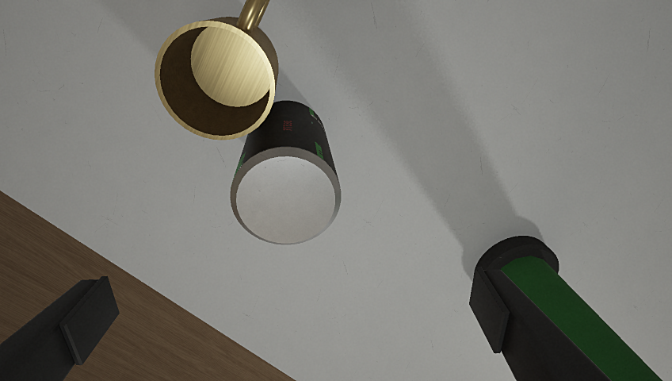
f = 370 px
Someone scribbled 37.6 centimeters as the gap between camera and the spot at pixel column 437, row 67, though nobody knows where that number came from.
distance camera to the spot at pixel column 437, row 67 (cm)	31.4
